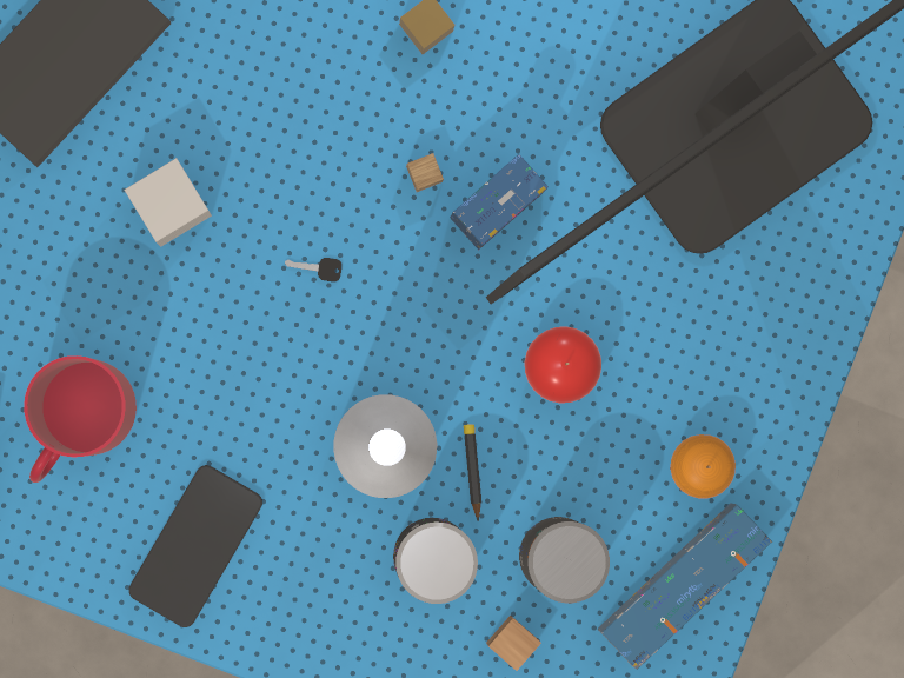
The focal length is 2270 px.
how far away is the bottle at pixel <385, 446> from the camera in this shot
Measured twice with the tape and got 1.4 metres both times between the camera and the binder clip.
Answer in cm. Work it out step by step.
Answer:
Physical size ~ 8.6 cm
Endpoints: (333, 446), (436, 446)
Apparent size = 436 - 333 = 103 px
Distance = focal length * physical size / apparent size = 2270 * 8.6 / 103 = 189.5 cm
